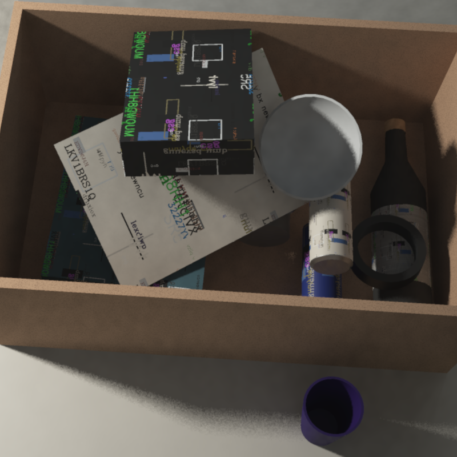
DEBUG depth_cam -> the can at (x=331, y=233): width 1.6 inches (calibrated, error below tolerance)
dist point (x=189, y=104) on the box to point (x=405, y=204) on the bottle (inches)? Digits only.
10.7
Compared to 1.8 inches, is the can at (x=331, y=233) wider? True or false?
false
